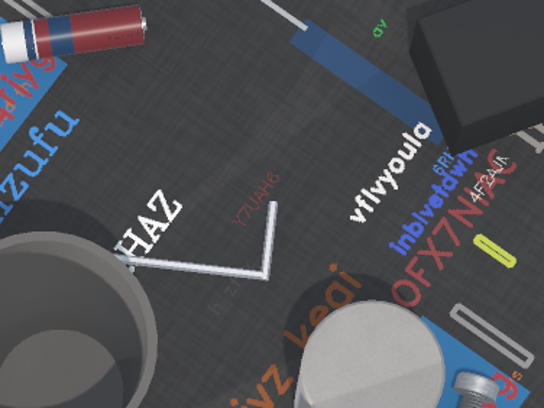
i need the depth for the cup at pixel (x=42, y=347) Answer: ~92.6 cm.
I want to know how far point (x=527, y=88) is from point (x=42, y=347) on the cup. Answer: ~19 cm.
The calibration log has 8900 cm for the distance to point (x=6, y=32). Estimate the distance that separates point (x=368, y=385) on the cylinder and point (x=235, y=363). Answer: ~9.1 cm.
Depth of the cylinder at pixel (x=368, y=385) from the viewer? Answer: ~85.1 cm.
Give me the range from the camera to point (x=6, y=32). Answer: I think there's been a mix-up: it looks like 94.2 cm, not 8900 cm.
